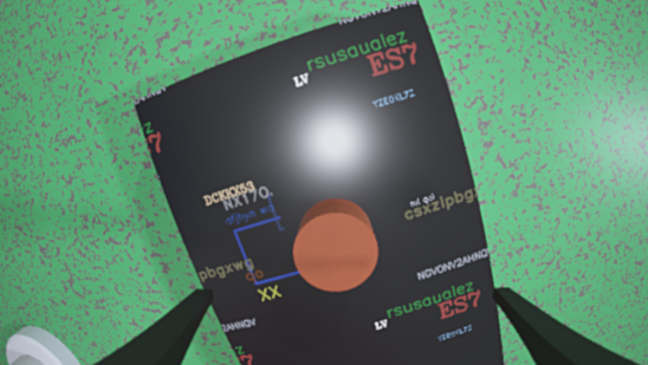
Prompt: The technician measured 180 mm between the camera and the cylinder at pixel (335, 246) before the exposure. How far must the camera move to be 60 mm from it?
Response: 120 mm

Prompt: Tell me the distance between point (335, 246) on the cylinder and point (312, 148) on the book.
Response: 56 mm

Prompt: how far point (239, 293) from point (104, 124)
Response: 161 mm

